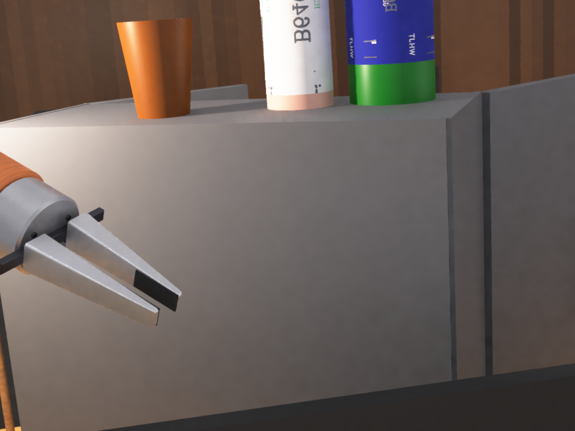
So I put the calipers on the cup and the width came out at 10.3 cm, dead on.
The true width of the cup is 10.3 cm.
